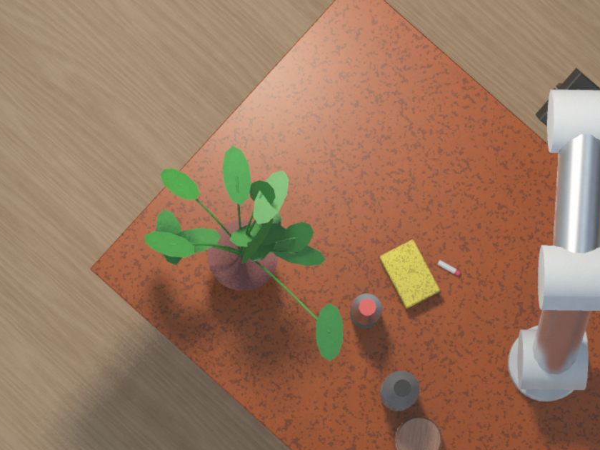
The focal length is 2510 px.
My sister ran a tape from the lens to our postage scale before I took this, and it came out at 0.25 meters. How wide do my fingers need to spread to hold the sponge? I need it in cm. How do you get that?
Depth ≈ 456.3 cm
Edges: (392, 283), (426, 265)
Size in pixels = √((426 − 392)² + (283 − 265)²) = 38 px
True size = depth × size in pixels ÷ focal length = 456.3 × 38 ÷ 2510 = 6.9 cm
